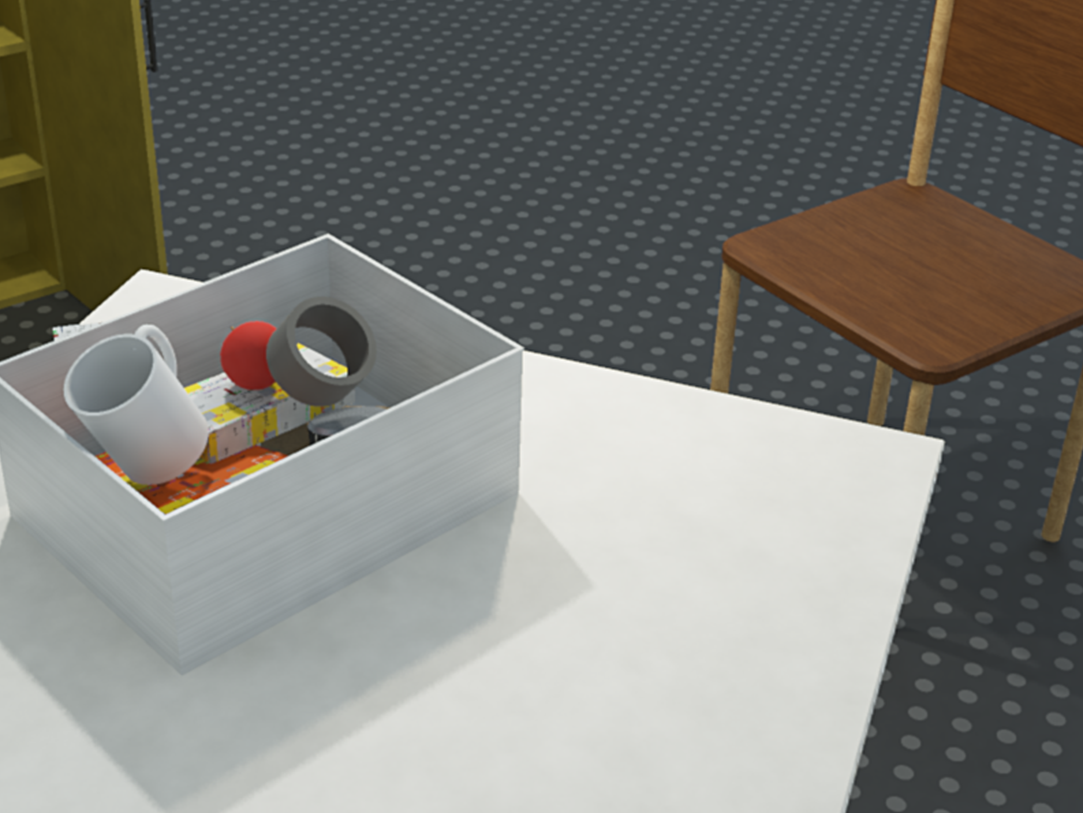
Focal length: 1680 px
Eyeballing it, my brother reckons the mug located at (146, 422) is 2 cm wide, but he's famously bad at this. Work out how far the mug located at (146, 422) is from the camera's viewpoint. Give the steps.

Physical size ≈ 8.9 cm
Opposite edges: (90, 431), (183, 388)
Apparent size = √((183 - 90)² + (431 - 388)²) = 102 px
Depth = focal length × physical size / apparent size = 1680 × 8.9 / 102 = 146.6 cm
